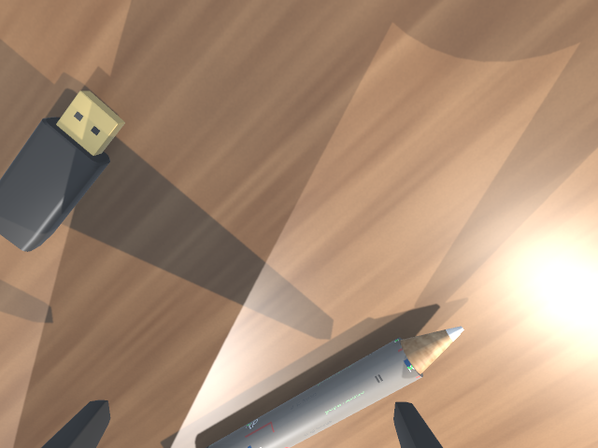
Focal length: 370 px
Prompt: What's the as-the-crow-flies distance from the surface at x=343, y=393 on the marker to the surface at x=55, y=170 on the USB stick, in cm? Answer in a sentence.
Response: The vector from the surface at x=343, y=393 on the marker to the surface at x=55, y=170 on the USB stick has a length of 10.7 cm.

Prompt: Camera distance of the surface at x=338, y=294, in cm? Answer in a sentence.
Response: The distance from the camera to the surface at x=338, y=294 is 12.1 cm.

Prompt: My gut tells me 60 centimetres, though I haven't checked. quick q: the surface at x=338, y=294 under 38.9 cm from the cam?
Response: yes

